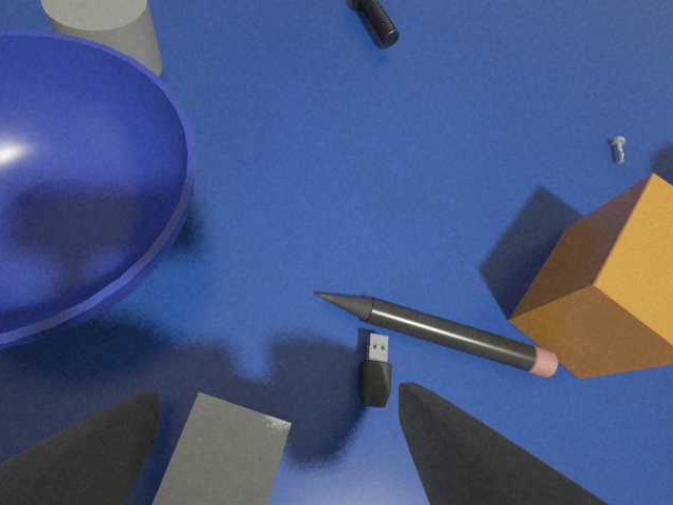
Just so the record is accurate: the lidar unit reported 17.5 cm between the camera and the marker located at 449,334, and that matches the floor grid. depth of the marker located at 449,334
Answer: 17.5 cm.
